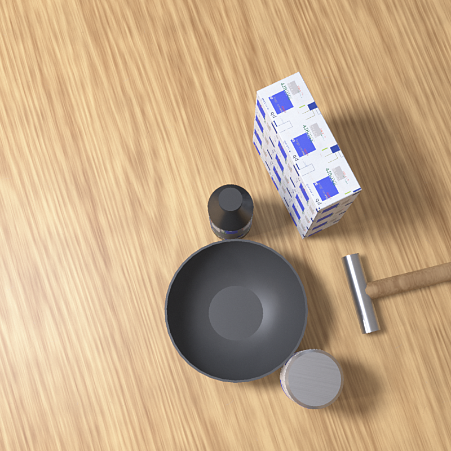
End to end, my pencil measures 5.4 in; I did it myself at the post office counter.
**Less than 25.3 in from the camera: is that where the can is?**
no

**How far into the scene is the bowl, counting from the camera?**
41.9 in

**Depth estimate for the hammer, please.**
41.4 in

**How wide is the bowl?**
7.5 in

